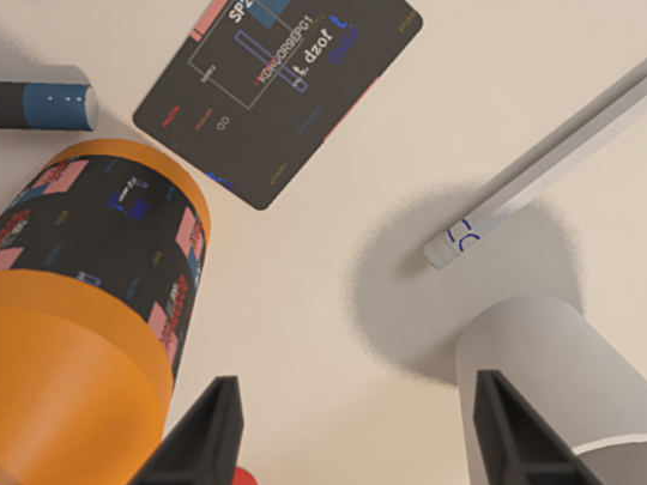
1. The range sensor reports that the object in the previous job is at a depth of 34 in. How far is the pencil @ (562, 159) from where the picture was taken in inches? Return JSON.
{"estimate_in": 8.4}
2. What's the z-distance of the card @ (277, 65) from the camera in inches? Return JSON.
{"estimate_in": 8.1}
